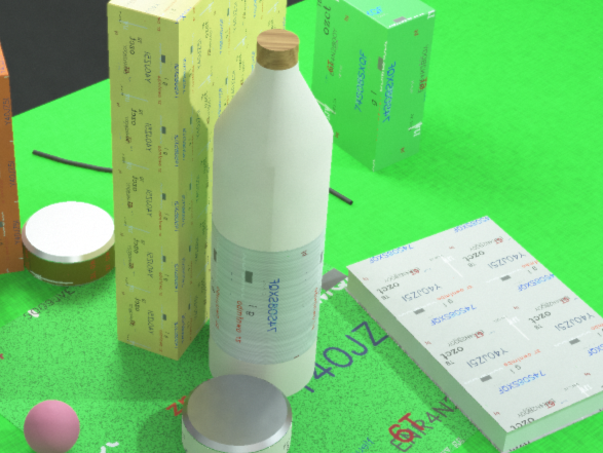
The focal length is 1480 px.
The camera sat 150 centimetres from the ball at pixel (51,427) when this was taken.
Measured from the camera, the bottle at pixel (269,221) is 147 centimetres away.
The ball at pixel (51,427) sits 150 centimetres from the camera.
